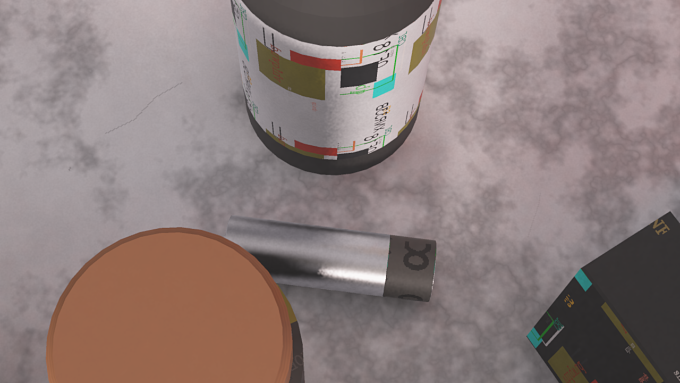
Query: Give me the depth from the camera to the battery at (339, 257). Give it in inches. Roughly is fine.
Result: 14 inches
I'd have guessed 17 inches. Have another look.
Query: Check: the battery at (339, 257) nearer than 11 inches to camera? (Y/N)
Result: N
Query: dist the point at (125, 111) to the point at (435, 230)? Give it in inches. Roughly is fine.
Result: 5 inches
